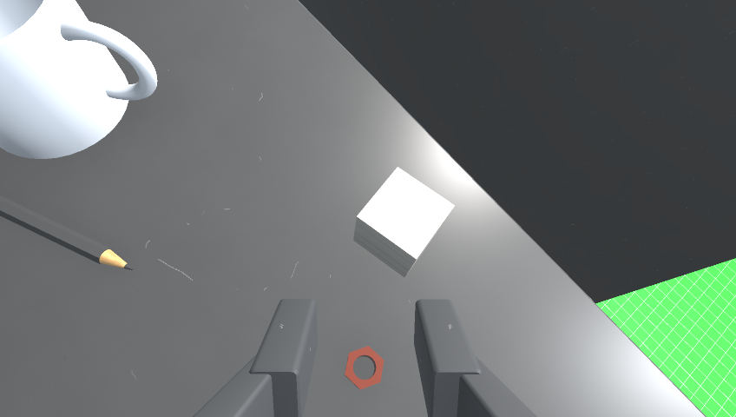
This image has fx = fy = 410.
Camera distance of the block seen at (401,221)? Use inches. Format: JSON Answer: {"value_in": 8.8}
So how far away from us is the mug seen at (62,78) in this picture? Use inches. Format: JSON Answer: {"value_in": 9}
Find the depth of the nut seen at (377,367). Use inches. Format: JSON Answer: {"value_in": 8.7}
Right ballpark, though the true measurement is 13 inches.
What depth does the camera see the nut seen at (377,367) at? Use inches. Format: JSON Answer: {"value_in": 13}
